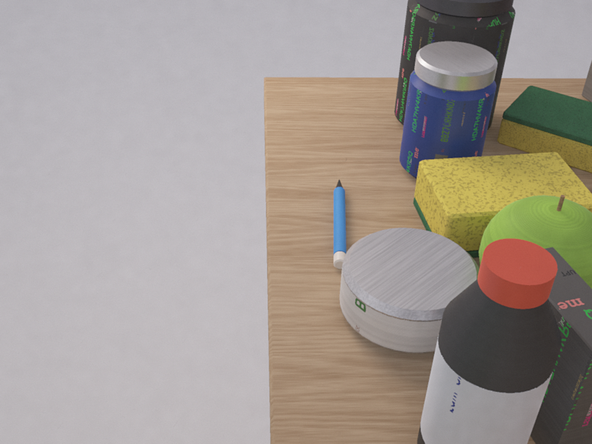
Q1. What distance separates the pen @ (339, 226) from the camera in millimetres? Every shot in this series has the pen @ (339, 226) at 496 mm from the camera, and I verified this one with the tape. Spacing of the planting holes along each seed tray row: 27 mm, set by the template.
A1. 496

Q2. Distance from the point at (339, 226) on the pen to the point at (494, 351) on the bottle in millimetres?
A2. 217

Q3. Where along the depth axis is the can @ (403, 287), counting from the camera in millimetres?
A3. 410

